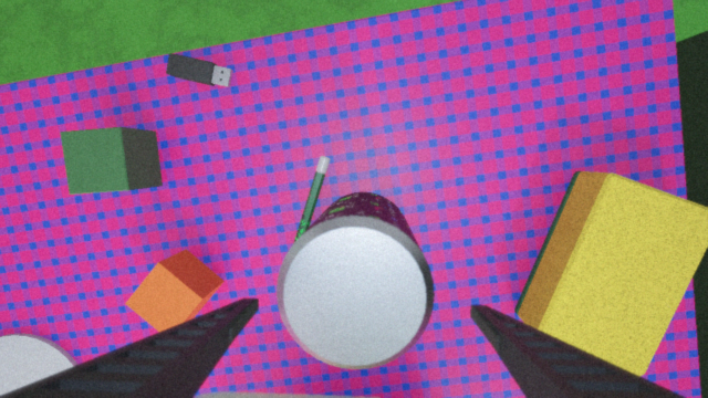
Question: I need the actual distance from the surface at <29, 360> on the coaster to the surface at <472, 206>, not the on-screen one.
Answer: 358mm

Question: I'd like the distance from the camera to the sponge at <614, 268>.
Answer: 229mm

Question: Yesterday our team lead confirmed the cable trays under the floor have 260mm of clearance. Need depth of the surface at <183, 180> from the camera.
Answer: 279mm

